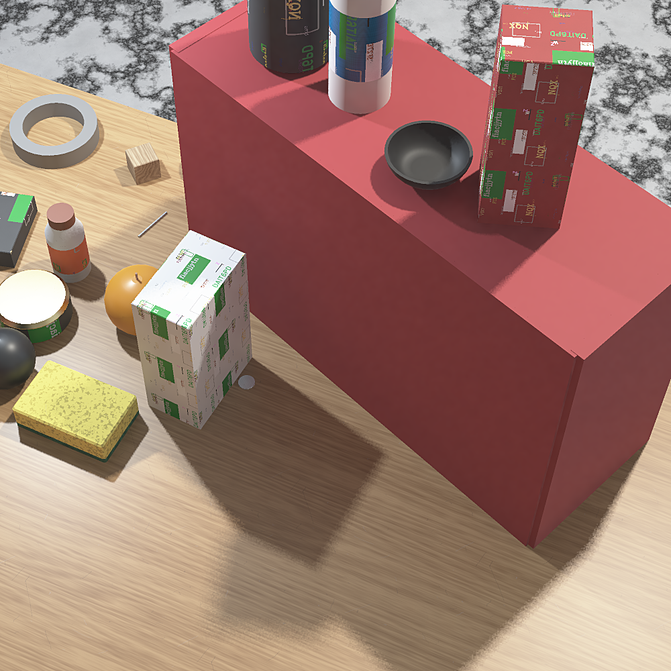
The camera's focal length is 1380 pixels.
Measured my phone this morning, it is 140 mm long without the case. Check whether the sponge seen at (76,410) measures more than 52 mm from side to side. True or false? true
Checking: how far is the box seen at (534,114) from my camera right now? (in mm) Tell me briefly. I'd say 1109 mm.
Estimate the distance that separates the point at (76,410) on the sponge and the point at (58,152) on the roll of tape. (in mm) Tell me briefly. Roughly 389 mm in a straight line.
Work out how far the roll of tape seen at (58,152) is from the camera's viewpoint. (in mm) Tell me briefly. It's roughly 1680 mm from the lens.
